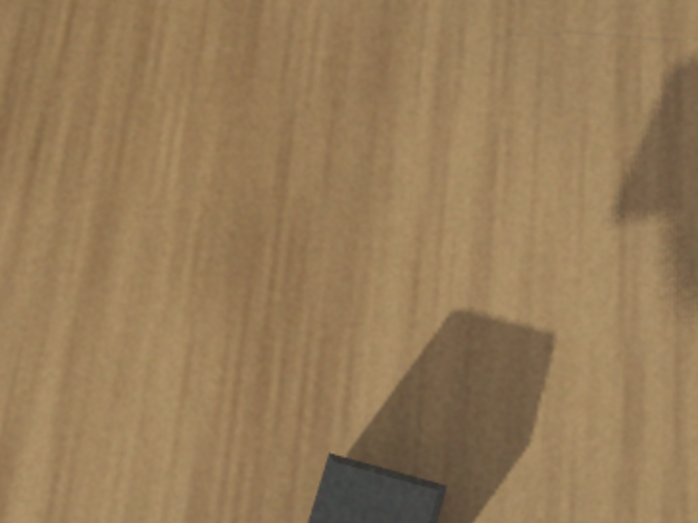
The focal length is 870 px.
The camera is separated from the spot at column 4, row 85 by 0.176 metres.
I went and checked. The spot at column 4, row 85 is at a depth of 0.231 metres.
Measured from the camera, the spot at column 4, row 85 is 0.231 metres away.
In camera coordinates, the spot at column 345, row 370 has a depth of 0.201 metres.
